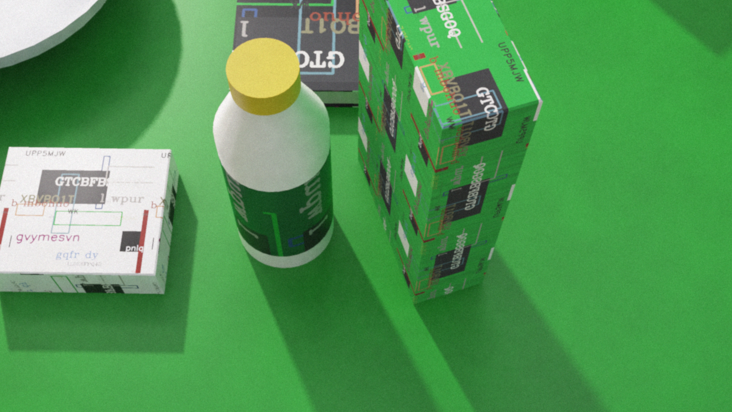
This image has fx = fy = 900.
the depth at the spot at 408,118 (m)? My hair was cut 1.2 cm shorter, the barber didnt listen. 0.369 meters
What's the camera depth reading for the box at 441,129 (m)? 0.325 meters
